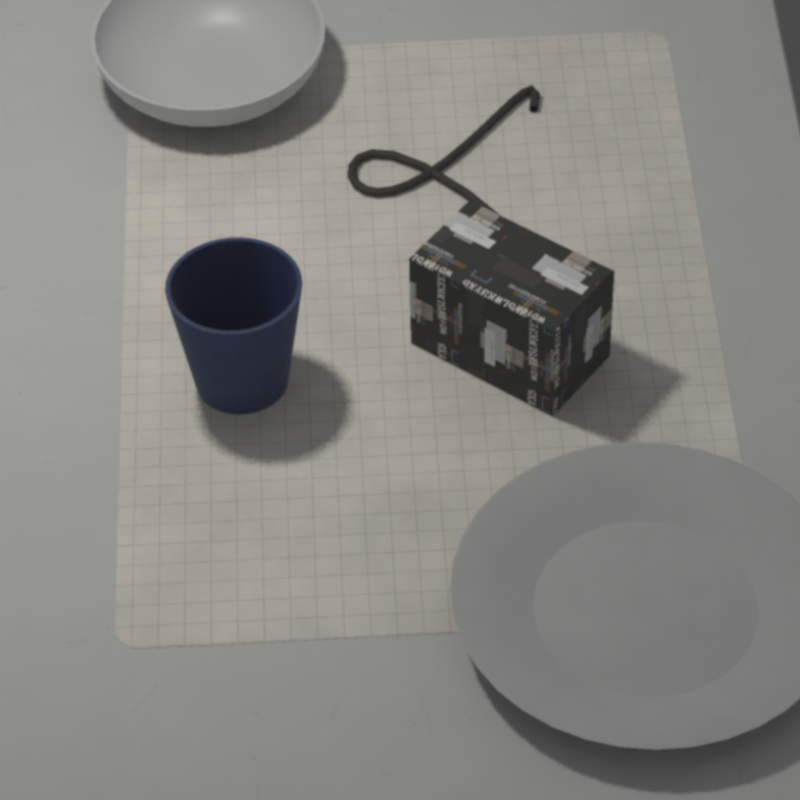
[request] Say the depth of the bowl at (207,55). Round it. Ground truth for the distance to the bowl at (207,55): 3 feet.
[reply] 3 feet
